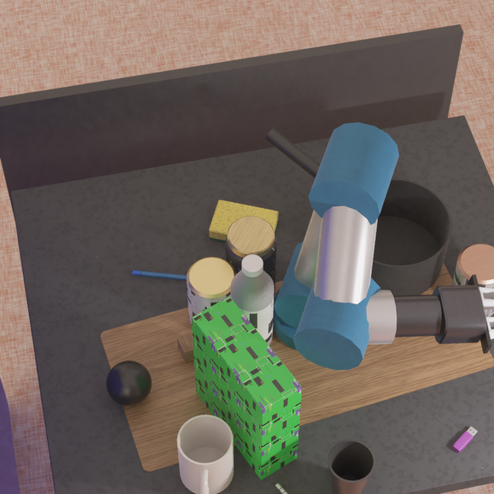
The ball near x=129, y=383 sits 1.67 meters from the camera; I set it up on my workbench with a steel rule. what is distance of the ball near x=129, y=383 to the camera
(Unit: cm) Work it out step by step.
Depth = 167.0 cm (from the question)
There's nothing to calculate: the depth is 167.0 cm.
